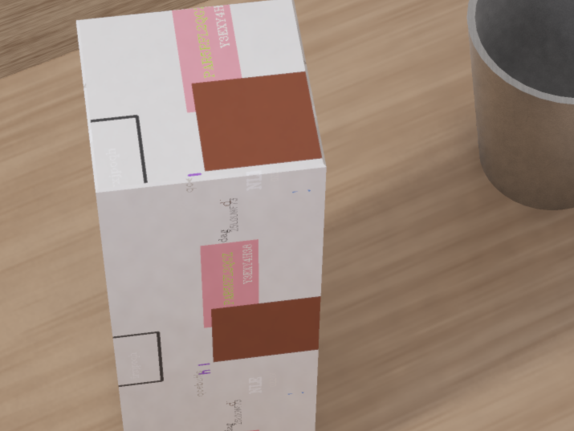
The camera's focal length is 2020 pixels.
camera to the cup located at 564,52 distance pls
0.812 m.
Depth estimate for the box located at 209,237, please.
0.602 m.
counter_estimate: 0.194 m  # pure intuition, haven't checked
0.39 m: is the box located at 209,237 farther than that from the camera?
Yes.
